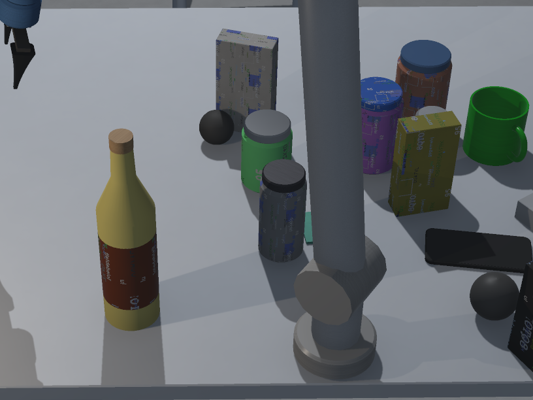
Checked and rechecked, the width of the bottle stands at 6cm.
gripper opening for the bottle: 6cm
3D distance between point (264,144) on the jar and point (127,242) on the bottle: 28cm
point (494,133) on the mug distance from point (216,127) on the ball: 35cm
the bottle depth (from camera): 123cm
